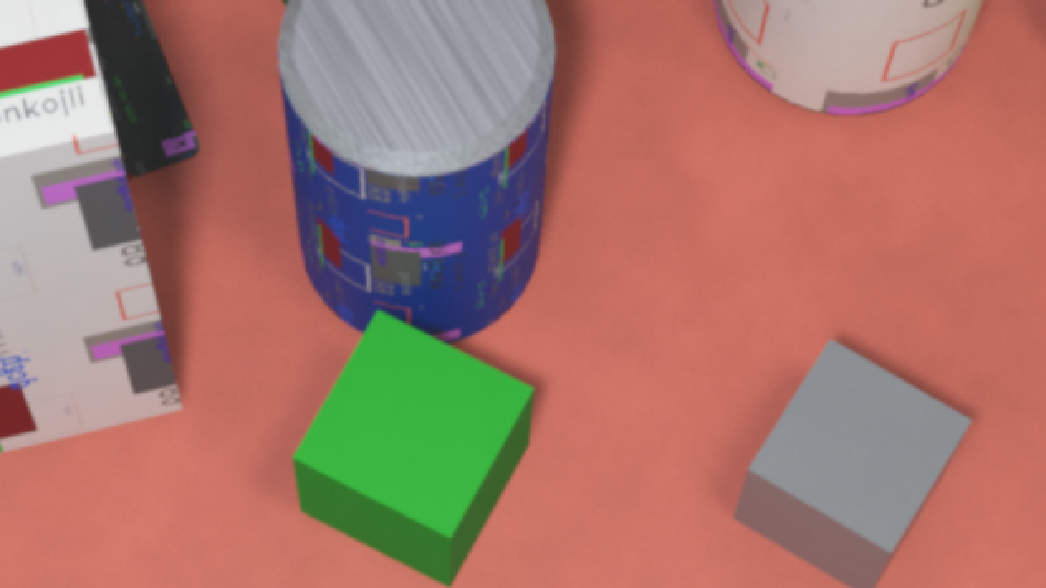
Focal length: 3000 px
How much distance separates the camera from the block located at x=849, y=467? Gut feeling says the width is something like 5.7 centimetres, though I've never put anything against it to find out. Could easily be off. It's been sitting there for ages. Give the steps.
Physical span ~ 4.3 cm
Edge pixels: (776, 424), (921, 510)
Span in the image = sqrt((921 - 776)**2 + (510 - 424)**2) = 169 px
Distance = focal length * physical span / span in the image = 3000 * 4.3 / 169 = 76.3 cm
